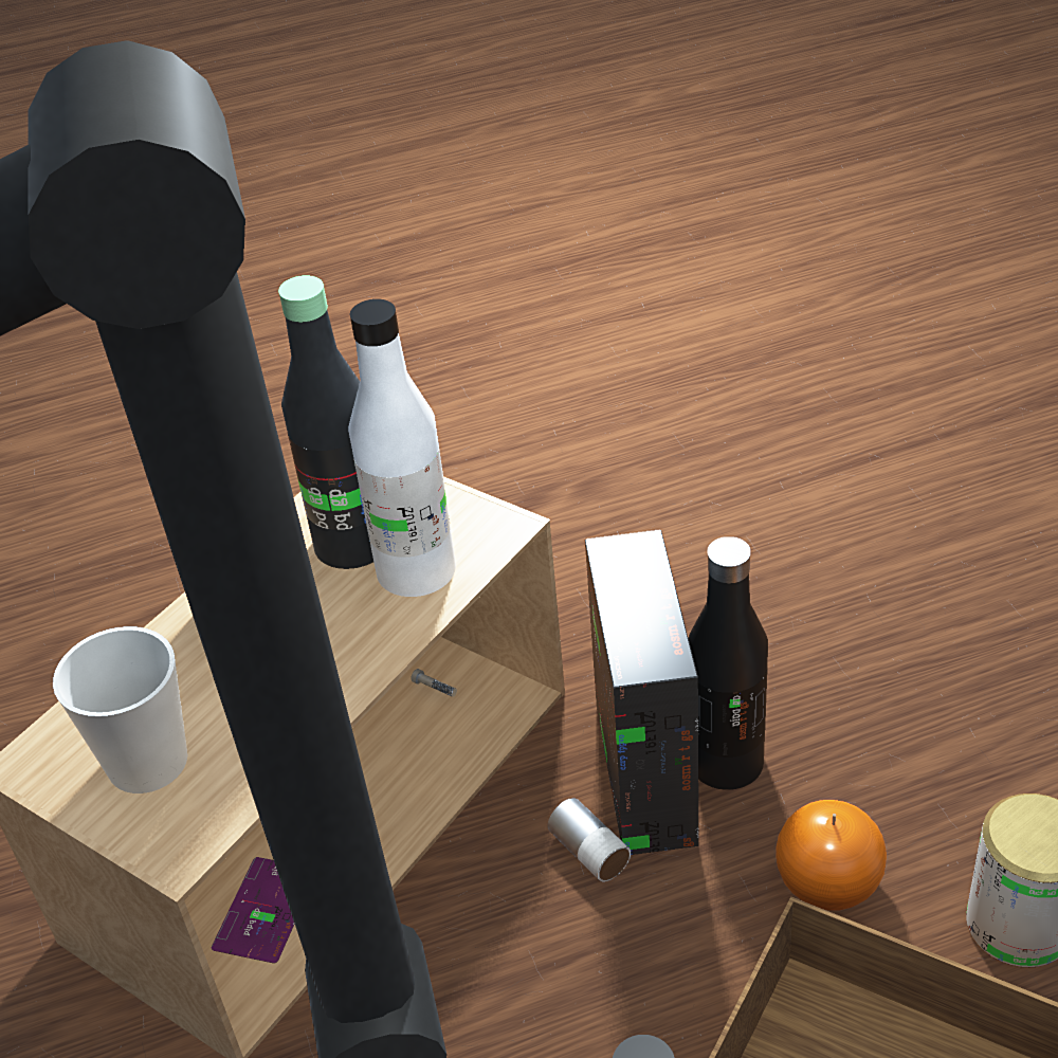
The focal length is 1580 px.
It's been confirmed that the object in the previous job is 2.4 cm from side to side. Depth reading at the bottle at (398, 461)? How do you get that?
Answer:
True size ≈ 5.8 cm
Edge pixels: (353, 454), (437, 440)
Size in the image = √((437 − 353)² + (454 − 440)²) = 85 px
Depth = focal length × true size / size in the image = 1580 × 5.8 / 85 = 107.8 cm
